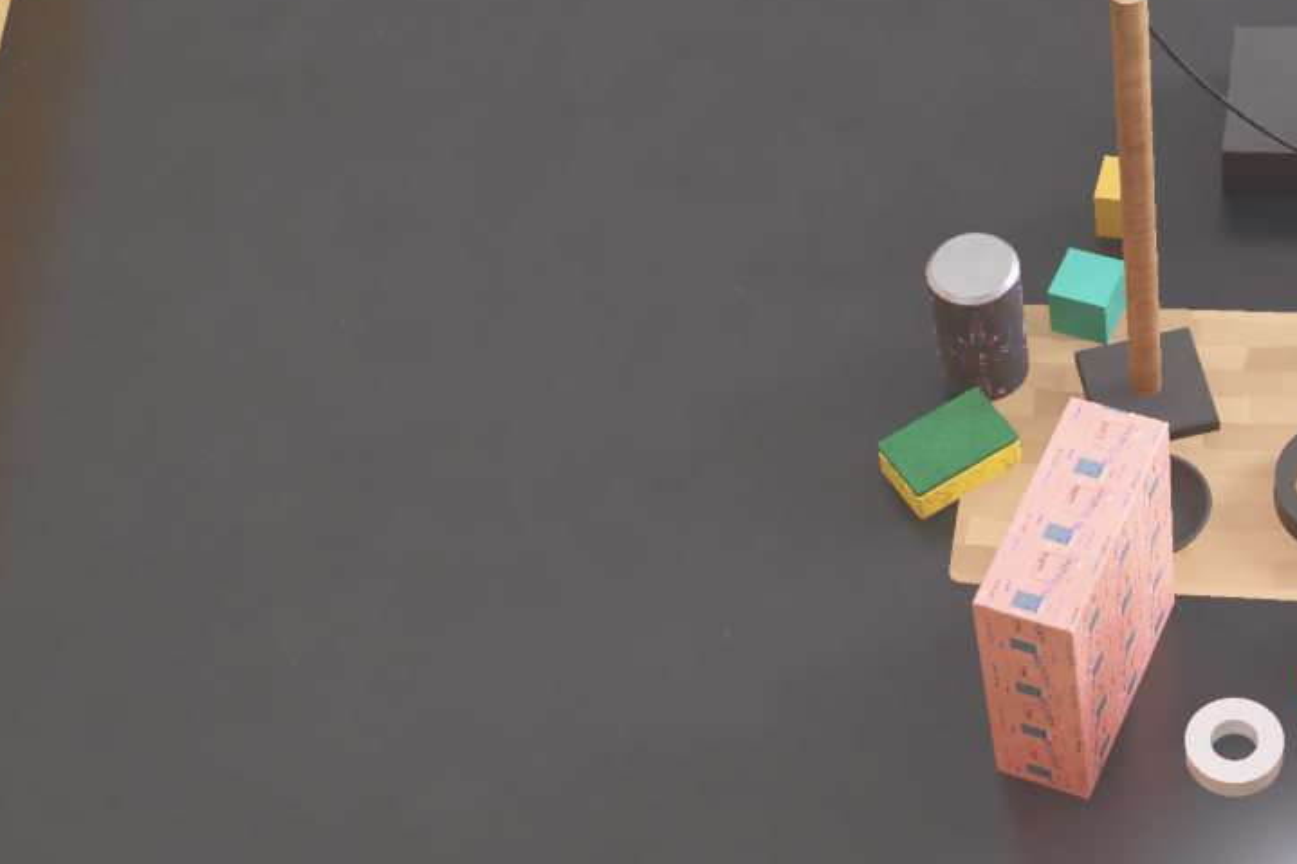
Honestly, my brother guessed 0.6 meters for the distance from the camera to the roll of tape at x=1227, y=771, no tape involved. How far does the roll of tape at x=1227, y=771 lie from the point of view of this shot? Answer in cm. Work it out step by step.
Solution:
Actual span ≈ 6.4 cm
Opposite edges: (1186, 747), (1283, 747)
Span in the image = 1283 - 1186 = 97 px
Focal length ≈ 2640 px
Distance = focal length × actual span / span in the image = 2640 × 6.4 / 97 = 174.2 cm
